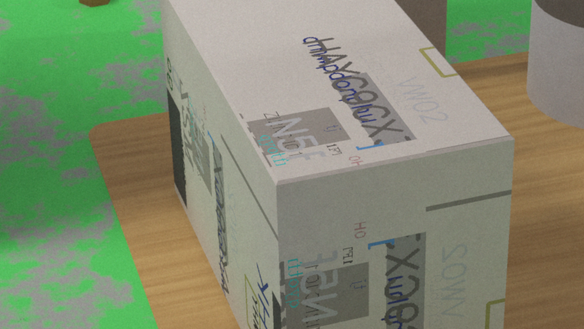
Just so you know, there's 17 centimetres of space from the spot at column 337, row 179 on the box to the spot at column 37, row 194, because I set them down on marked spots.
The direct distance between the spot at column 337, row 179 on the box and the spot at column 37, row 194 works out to 17 centimetres.
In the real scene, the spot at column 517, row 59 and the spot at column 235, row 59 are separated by 19.2 centimetres, point to point.
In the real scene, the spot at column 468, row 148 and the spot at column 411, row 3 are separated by 18 centimetres, point to point.
